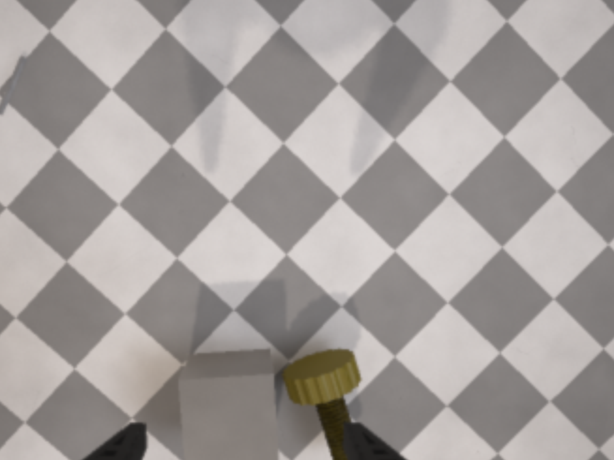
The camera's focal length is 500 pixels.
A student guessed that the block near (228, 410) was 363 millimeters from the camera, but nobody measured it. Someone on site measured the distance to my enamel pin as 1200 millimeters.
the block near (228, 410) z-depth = 223 millimeters
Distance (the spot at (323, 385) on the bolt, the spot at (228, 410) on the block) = 46 millimeters
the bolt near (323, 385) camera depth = 234 millimeters
